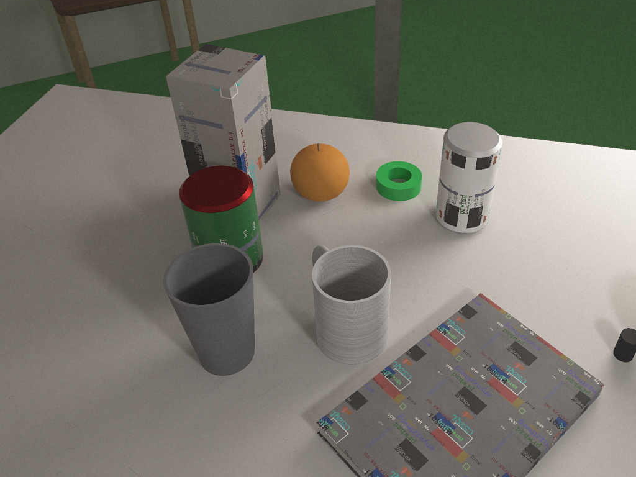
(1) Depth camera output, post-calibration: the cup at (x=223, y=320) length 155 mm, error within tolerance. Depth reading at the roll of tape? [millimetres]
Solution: The depth is 989 mm.
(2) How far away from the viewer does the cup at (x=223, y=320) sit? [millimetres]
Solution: That's 670 mm.
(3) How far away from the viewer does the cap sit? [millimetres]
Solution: The camera is 765 mm from the cap.
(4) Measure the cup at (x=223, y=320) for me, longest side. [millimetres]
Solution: It's 155 mm.
